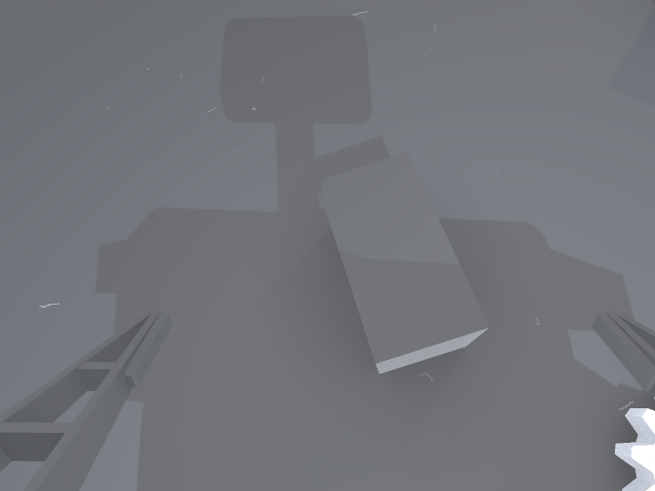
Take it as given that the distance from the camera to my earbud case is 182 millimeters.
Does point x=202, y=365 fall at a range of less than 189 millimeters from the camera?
yes
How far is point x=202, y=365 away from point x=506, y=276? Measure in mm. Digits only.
121
